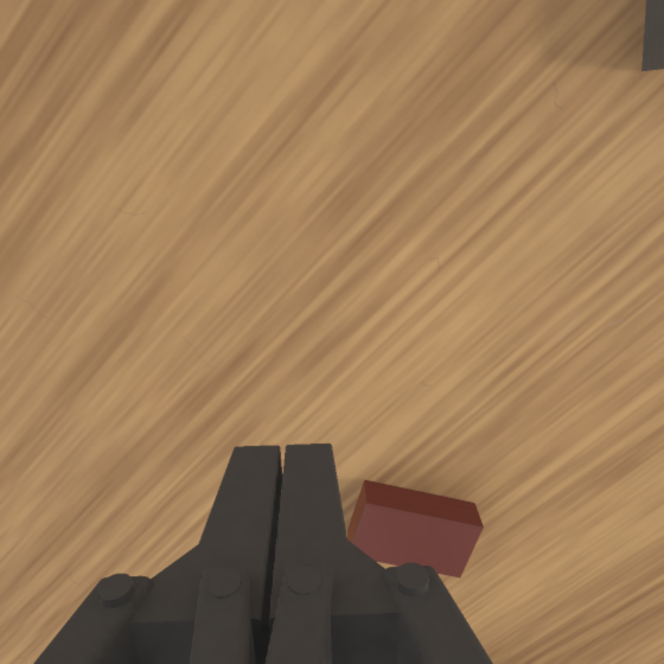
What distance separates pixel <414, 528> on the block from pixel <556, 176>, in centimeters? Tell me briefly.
Straight line: 16.5 centimetres.

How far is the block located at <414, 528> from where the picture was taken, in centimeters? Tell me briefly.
Somewhere near 25.2 centimetres.

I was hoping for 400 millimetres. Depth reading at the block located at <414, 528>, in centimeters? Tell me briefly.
About 25.2 centimetres from the camera.

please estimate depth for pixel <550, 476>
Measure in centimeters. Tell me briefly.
I'd say 26.4 centimetres.

